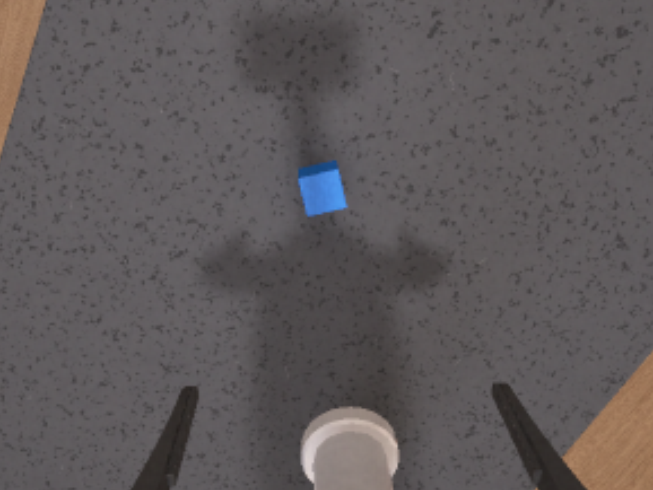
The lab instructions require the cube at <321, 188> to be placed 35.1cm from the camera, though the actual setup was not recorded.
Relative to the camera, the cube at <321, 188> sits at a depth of 41.3cm.
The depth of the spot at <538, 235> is 46.5cm.
